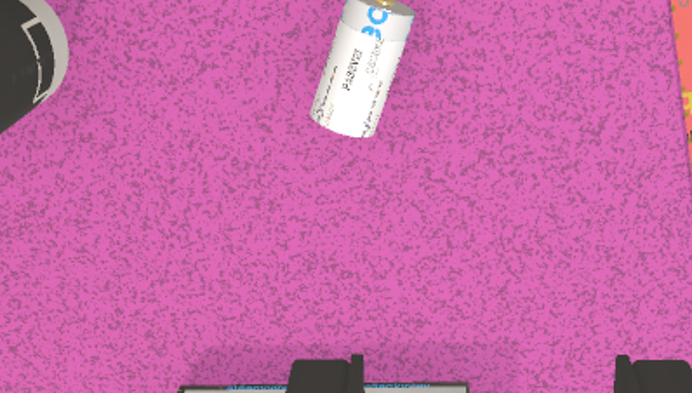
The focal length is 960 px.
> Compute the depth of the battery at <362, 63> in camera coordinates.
0.348m
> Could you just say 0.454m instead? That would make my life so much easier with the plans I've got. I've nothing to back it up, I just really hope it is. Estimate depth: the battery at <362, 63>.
0.348m
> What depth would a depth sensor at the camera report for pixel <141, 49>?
0.381m
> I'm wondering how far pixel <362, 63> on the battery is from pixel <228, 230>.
0.103m
